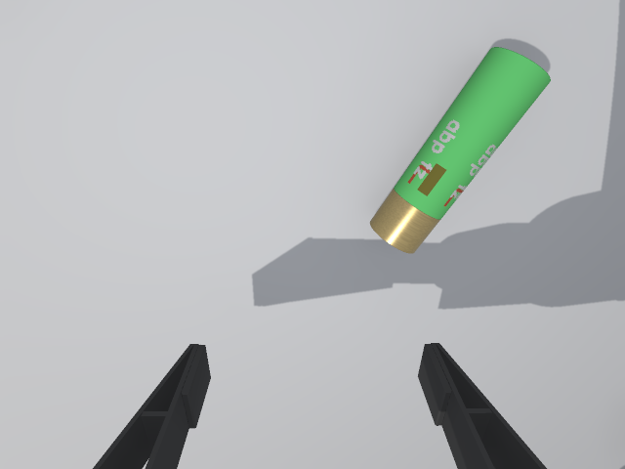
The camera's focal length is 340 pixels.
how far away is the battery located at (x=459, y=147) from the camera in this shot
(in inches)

4.4 inches

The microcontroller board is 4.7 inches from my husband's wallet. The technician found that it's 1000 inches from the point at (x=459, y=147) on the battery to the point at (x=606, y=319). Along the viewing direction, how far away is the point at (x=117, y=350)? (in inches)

7 inches

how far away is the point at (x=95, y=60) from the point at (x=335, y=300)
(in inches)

5.2 inches

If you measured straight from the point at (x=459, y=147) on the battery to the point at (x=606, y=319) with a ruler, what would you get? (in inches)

I think there's been a mix-up: it looks like 5.1 inches, not 1000 inches.

